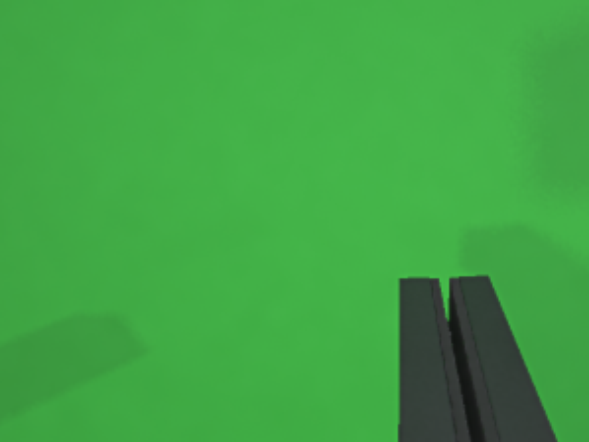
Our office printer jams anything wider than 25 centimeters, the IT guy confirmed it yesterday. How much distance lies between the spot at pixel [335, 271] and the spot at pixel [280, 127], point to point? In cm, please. Approximately 3.6 centimeters
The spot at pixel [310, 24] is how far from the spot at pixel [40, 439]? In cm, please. Approximately 10.6 centimeters
